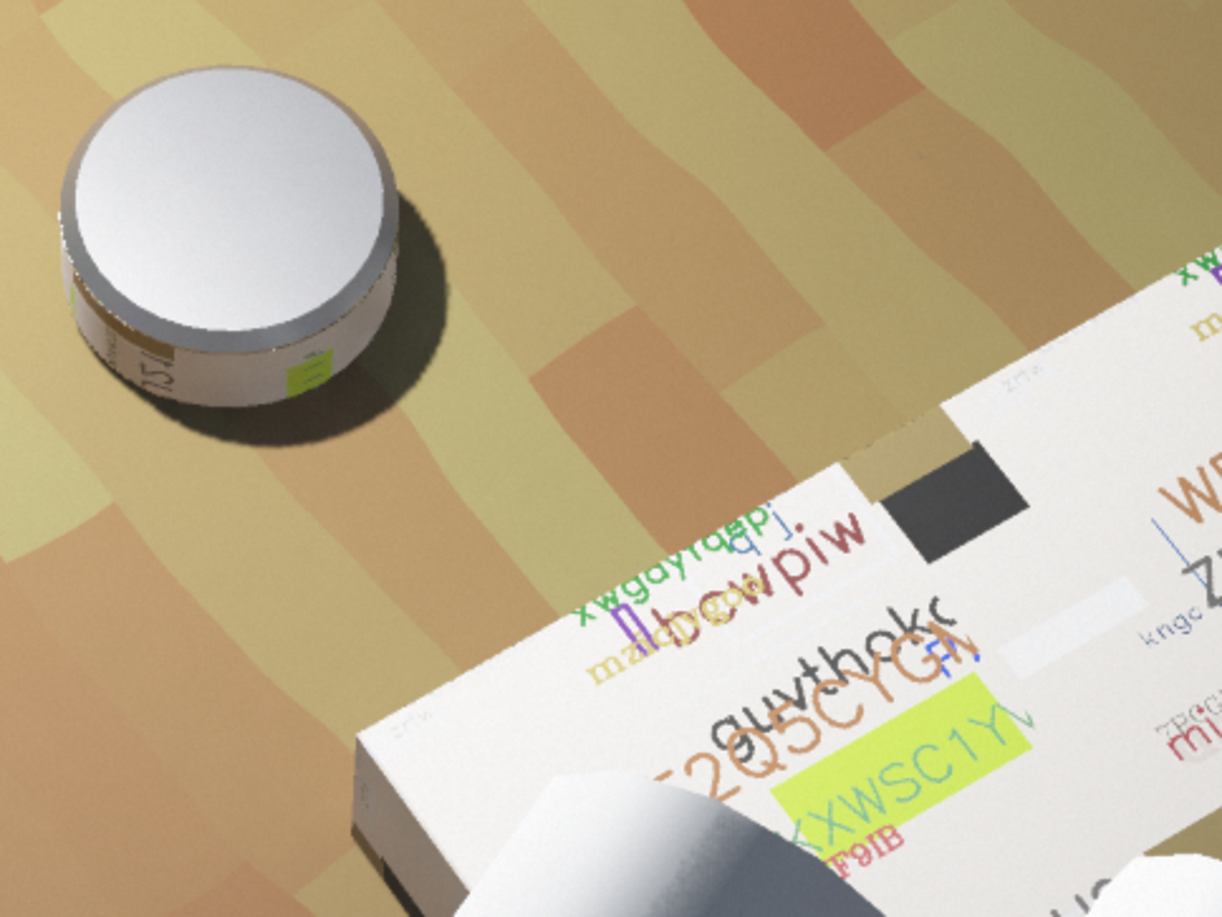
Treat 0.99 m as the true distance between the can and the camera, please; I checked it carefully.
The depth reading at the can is 0.99 m.
